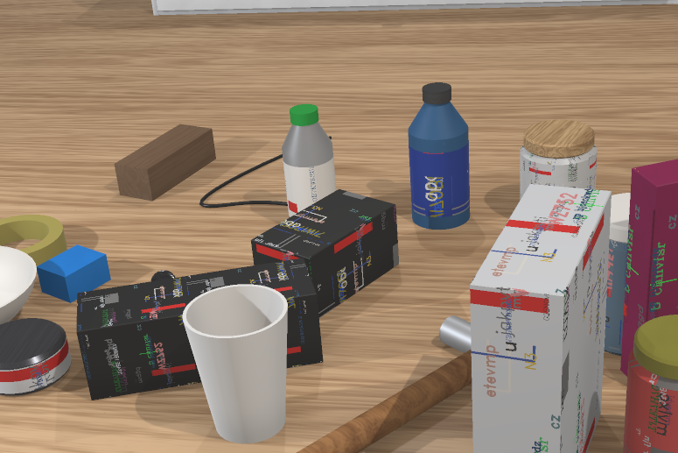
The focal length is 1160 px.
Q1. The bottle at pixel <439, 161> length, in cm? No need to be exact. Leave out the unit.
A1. 16

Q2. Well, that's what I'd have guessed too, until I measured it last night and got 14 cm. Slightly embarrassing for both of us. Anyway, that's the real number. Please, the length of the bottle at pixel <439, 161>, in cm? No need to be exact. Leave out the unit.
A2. 14

